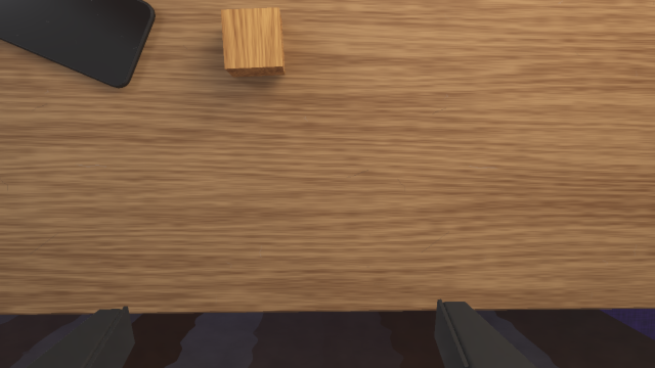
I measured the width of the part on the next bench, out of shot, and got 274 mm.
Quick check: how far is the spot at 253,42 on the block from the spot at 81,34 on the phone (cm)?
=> 15.2
